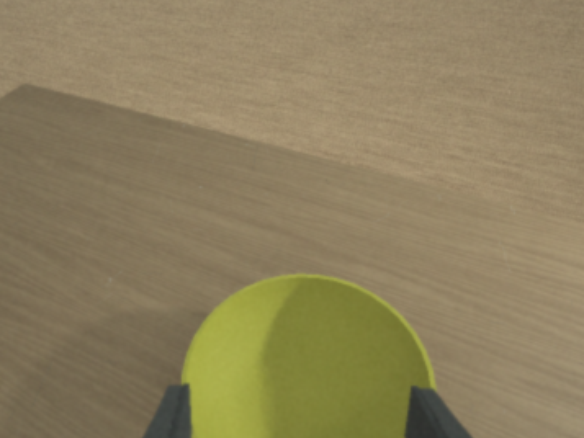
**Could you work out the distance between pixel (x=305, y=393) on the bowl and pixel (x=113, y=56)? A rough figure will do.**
253 cm

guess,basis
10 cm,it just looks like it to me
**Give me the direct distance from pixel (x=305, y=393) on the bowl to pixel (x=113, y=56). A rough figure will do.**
253 cm

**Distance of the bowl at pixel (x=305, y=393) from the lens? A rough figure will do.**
31 cm

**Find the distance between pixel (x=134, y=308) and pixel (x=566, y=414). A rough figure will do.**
32 cm

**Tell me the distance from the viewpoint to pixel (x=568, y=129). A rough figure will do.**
180 cm

